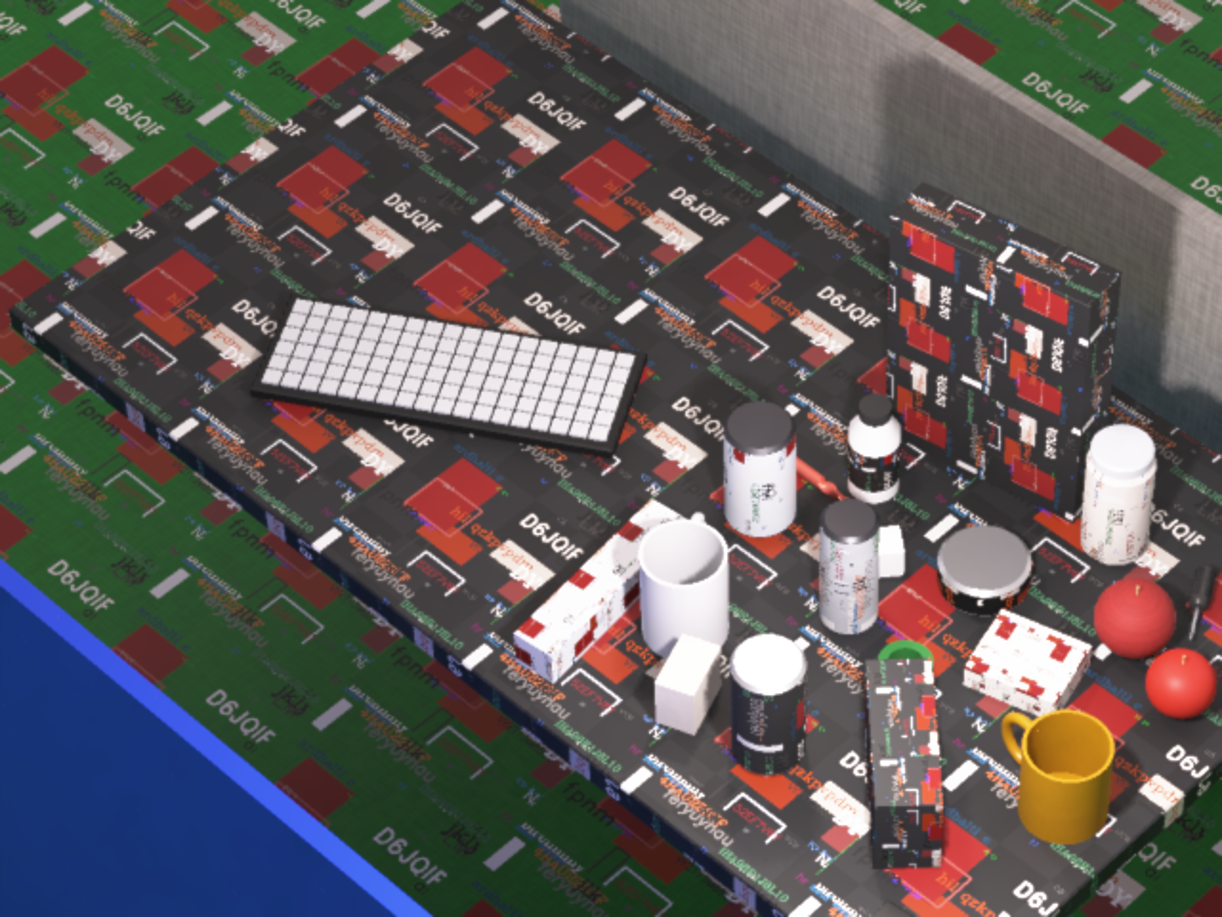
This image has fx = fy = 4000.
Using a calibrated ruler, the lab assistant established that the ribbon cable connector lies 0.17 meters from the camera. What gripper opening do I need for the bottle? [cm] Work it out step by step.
Depth ≈ 366.9 cm
Edge pixels: (848, 447), (898, 447)
Size in pixels = 898 − 848 = 50 px
Physical size = depth × size in pixels / focal length = 366.9 × 50 / 4000 = 4.6 cm
